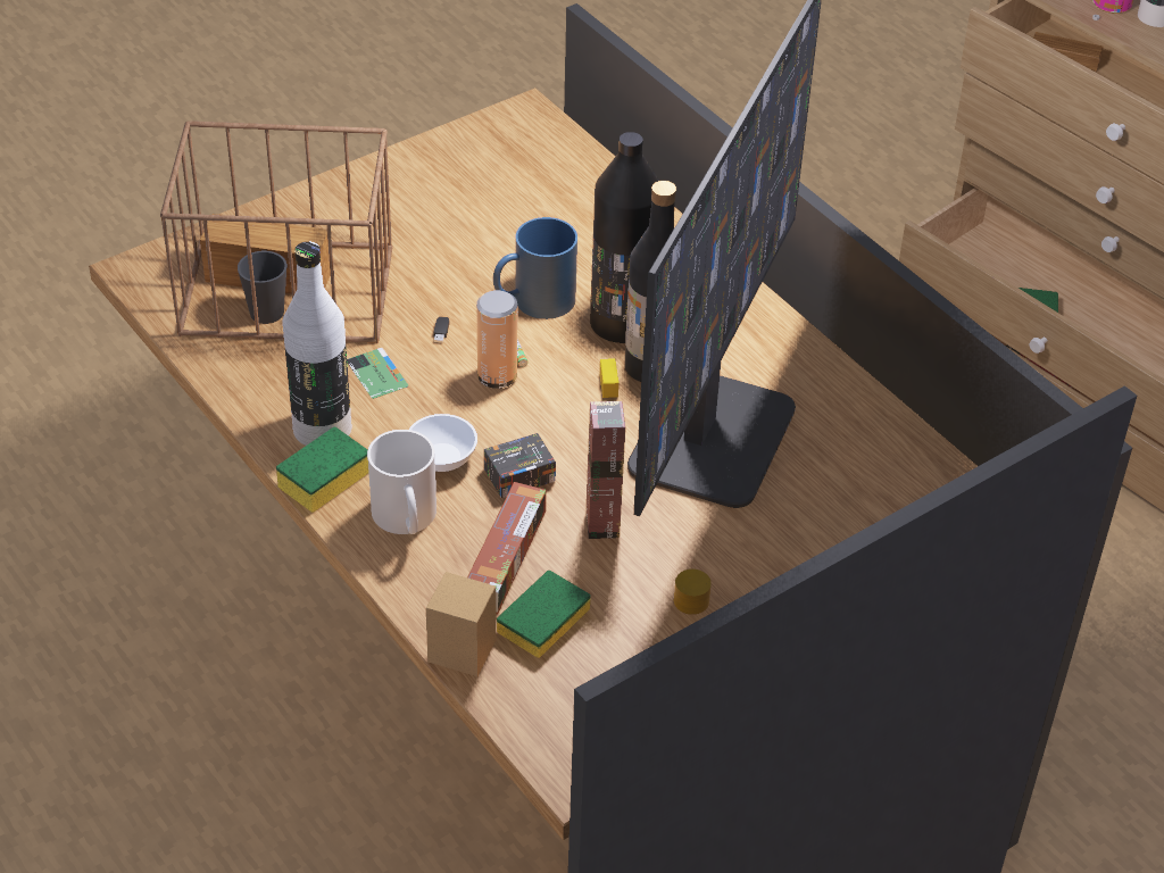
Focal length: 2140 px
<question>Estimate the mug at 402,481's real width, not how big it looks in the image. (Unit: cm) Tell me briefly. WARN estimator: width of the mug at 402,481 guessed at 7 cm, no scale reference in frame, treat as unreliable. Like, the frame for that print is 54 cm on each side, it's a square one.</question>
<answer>Approximately 8 cm.</answer>
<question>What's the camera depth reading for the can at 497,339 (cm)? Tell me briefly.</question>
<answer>About 278 cm from the camera.</answer>
